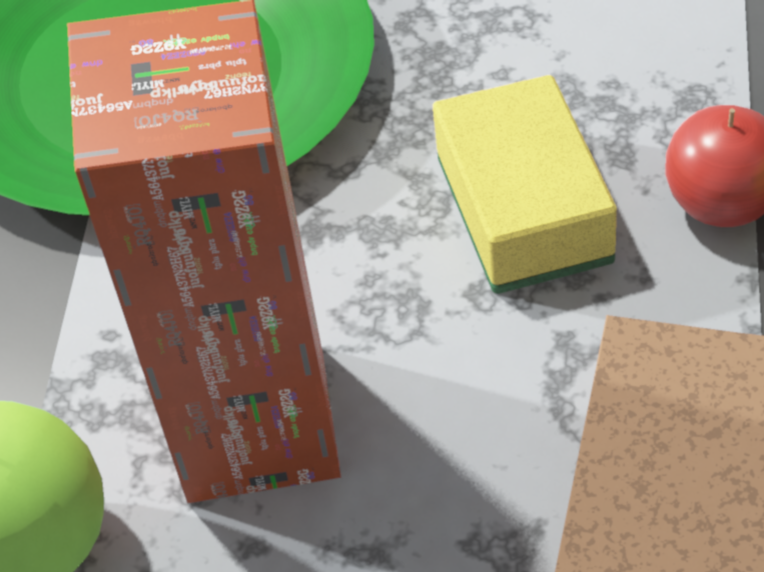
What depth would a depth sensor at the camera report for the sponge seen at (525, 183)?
It's 82.7 cm away.
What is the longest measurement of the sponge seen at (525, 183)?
Roughly 10.3 cm at its longest.
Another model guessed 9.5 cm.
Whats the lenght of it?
10.3 cm end to end.
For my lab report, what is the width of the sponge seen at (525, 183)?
roughly 6.8 cm
